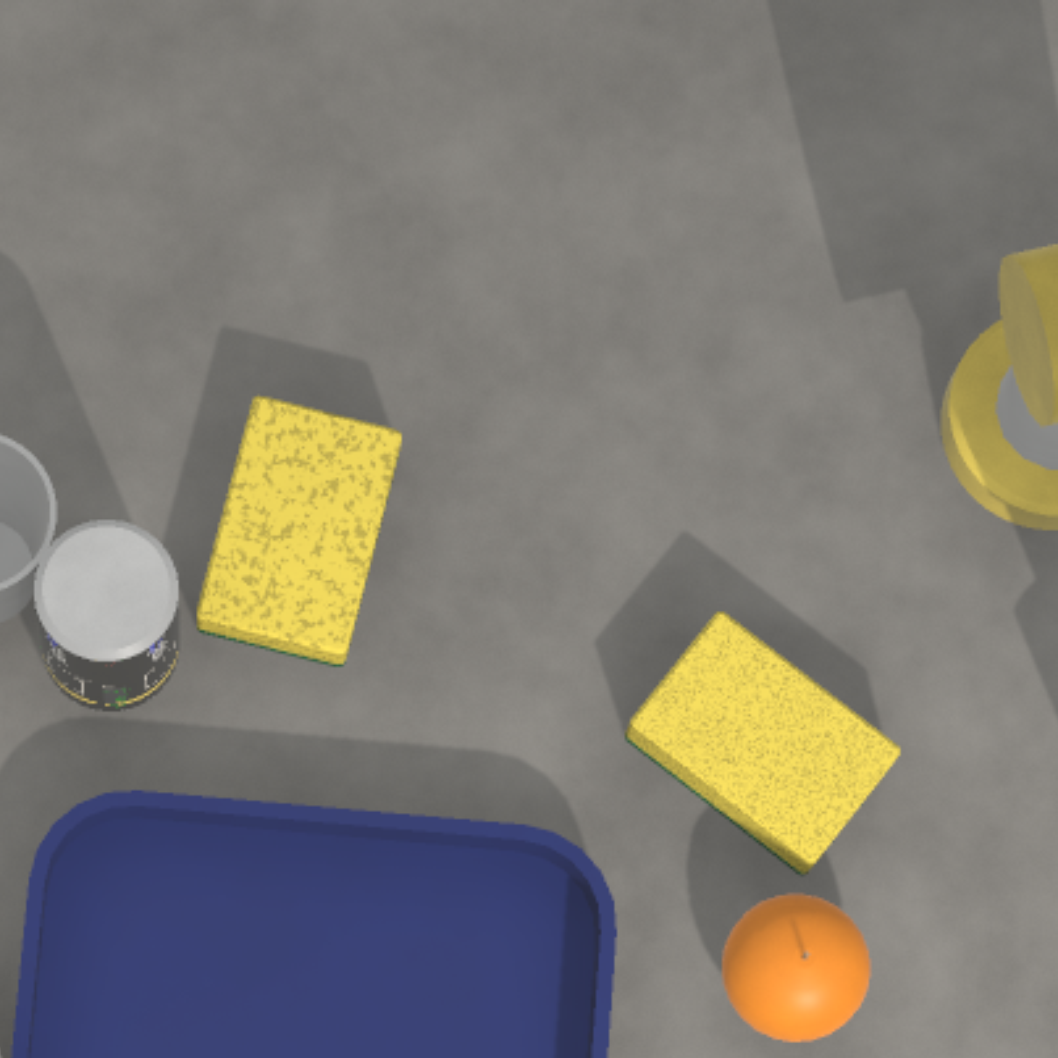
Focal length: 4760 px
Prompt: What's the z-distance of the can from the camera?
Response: 216 cm.

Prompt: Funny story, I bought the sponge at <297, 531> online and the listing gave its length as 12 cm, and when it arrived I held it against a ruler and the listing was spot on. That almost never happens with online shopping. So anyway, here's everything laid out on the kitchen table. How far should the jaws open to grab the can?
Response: 6 cm.

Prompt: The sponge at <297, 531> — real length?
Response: 12 cm.

